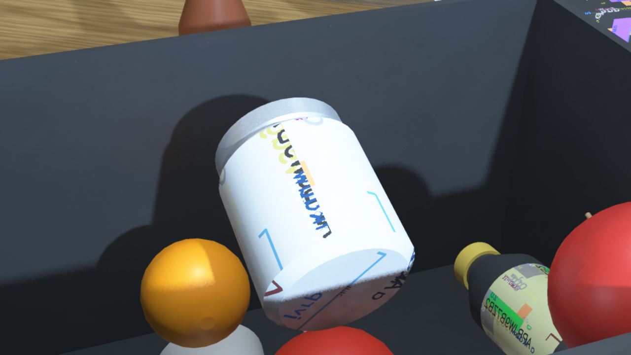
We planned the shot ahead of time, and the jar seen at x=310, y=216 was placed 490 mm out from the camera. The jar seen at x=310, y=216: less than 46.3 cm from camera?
nope

